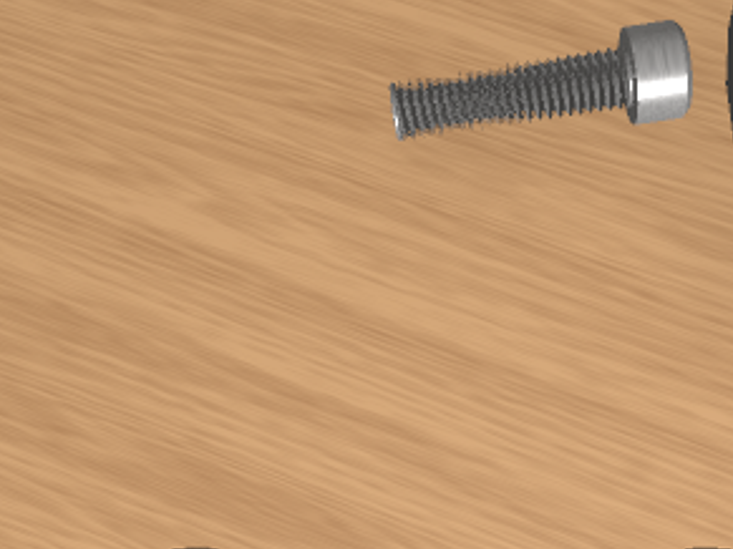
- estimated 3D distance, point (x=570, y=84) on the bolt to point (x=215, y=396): 12.5cm
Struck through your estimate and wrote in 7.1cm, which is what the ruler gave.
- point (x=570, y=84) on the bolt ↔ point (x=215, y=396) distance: 7.1cm
